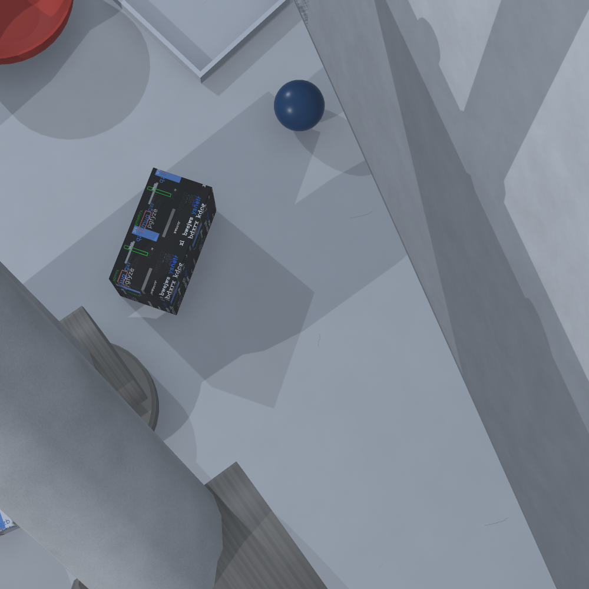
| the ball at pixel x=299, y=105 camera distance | 1102 mm |
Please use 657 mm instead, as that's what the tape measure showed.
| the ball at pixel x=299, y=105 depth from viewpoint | 657 mm |
